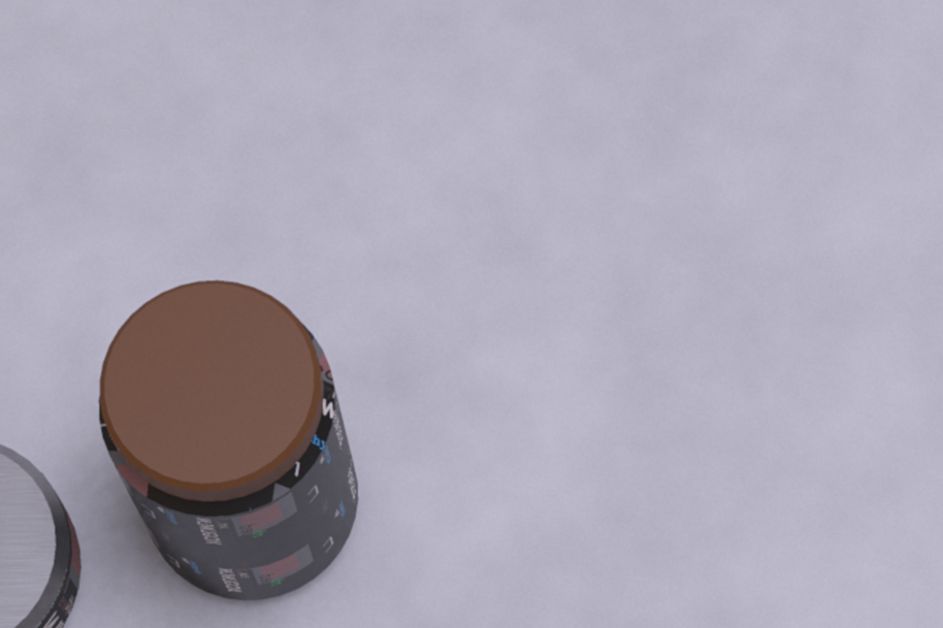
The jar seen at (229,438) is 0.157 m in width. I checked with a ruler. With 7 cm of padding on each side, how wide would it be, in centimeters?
29.7 cm
